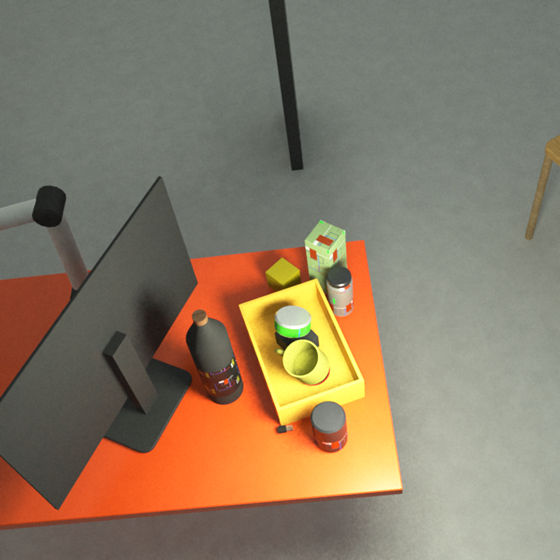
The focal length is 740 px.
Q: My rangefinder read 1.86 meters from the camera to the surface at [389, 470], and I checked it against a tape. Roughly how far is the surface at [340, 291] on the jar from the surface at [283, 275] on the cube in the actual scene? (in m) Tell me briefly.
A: It comes to 0.21 meters.
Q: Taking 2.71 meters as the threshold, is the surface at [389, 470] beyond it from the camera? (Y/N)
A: N
